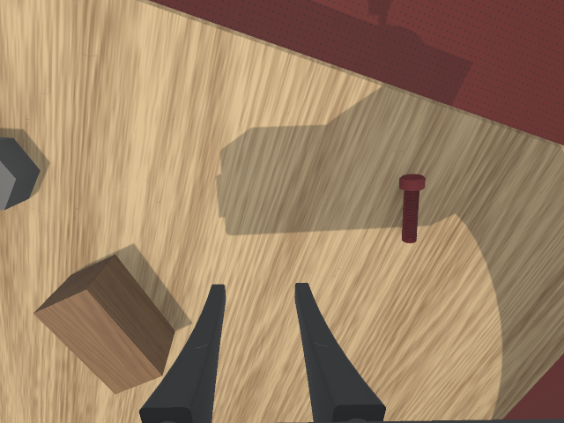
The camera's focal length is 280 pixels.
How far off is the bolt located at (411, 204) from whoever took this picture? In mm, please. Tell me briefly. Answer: Looks like 160 mm.
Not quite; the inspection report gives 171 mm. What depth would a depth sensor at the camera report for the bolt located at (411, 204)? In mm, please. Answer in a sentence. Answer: That's 171 mm.
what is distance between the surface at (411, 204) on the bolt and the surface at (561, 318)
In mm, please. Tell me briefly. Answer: Straight line: 182 mm.
